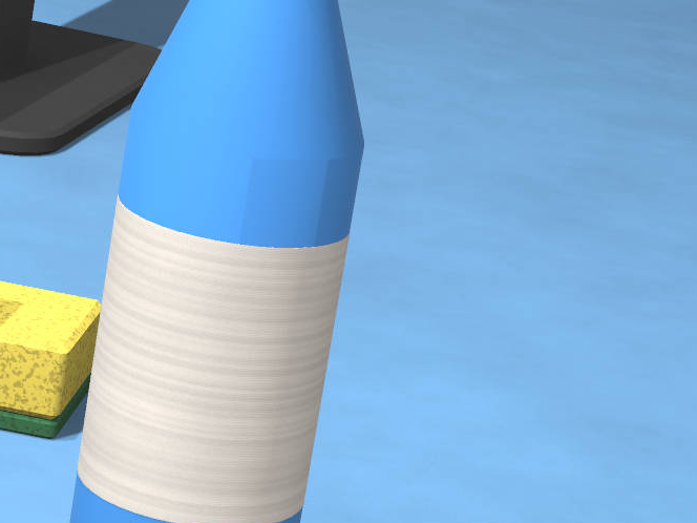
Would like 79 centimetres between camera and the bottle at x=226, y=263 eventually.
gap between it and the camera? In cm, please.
Roughly 71.8 centimetres
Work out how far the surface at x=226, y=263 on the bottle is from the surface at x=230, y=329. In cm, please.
Roughly 1.7 centimetres
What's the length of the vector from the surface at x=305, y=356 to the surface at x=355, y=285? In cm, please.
Roughly 37.4 centimetres
